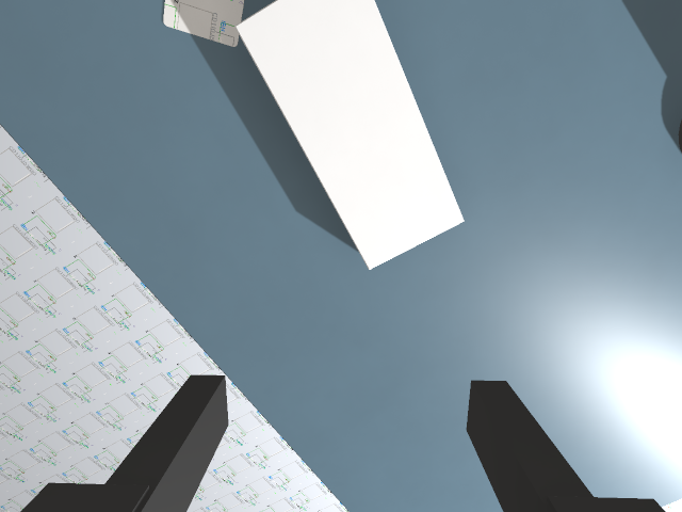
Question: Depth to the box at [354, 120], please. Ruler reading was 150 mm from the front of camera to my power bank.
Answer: Close to 271 mm.

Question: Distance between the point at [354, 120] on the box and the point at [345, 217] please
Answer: 75 mm or so.

